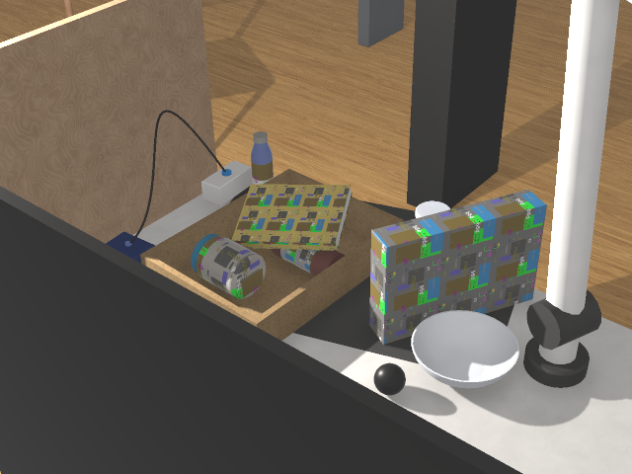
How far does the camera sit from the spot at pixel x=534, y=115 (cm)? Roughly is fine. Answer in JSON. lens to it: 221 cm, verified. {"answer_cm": 221}
